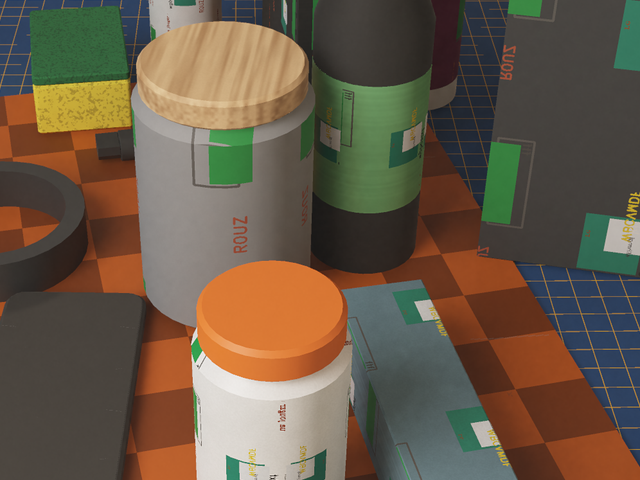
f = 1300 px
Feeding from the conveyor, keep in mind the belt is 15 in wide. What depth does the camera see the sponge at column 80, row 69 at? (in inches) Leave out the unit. 30.8
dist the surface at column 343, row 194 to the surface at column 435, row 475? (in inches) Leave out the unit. 7.4
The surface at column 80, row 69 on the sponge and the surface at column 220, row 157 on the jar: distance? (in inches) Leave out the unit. 9.1
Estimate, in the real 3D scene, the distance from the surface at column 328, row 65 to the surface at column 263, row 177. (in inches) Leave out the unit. 2.9
